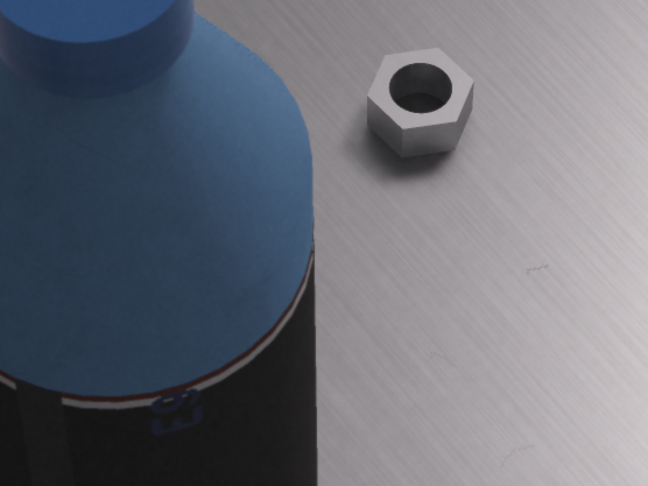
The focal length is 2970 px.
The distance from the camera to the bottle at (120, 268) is 44.3 centimeters.
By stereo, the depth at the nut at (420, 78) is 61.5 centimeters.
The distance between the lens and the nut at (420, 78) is 61.5 centimeters.
